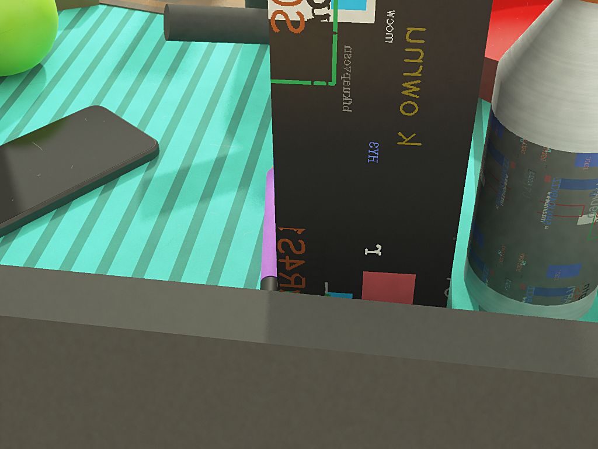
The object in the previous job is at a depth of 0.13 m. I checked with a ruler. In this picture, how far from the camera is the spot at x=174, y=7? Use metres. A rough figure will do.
0.48
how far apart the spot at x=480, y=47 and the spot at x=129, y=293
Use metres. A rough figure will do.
0.12
